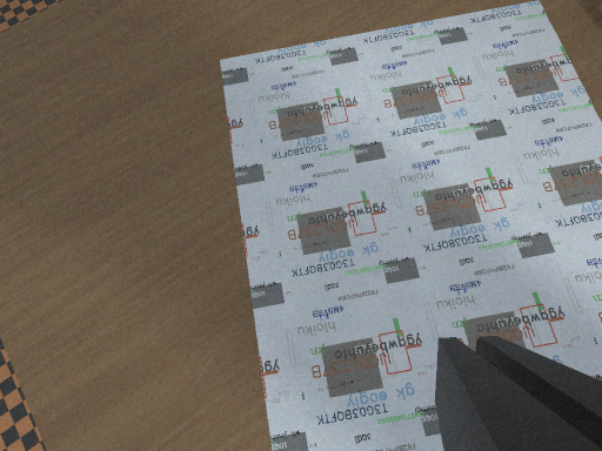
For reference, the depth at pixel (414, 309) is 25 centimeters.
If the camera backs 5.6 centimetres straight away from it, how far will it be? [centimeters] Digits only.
30.6

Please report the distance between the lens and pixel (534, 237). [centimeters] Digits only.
26

